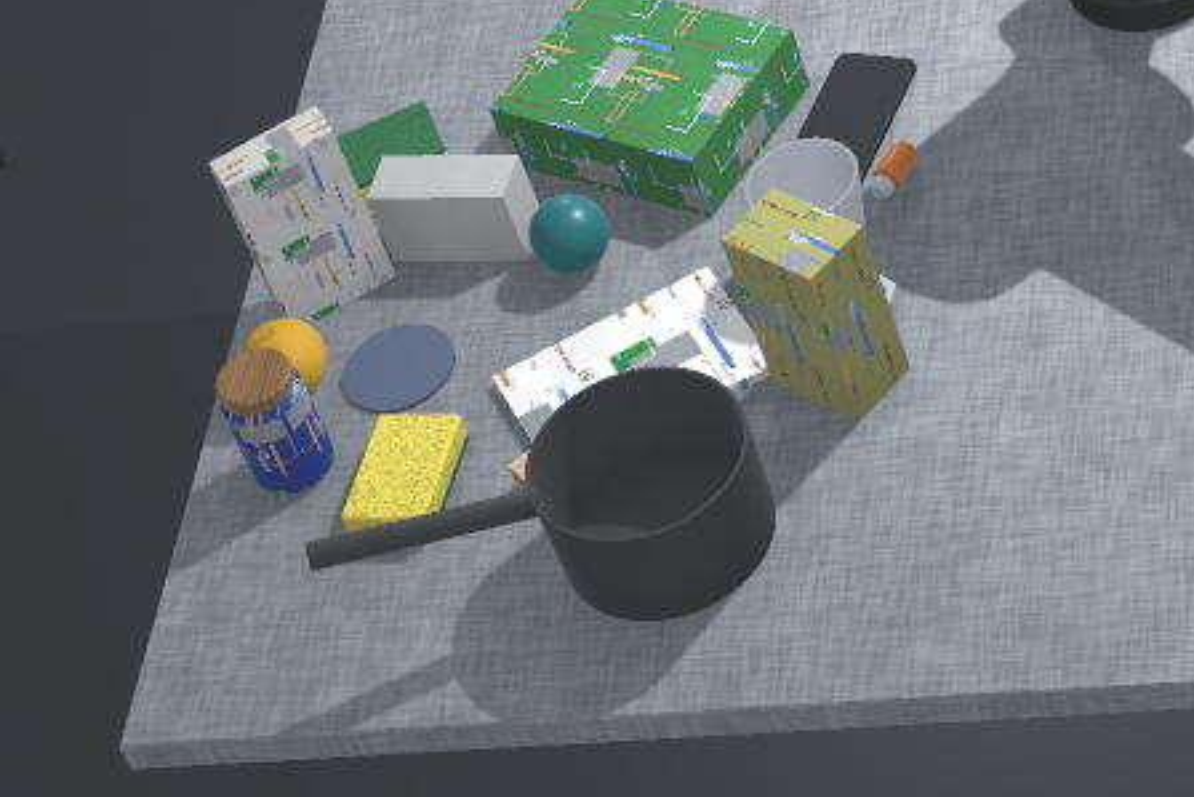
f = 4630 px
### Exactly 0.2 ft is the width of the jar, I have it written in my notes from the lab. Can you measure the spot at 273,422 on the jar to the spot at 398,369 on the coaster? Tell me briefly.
Straight line: 0.5 ft.

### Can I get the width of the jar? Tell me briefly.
0.2 ft

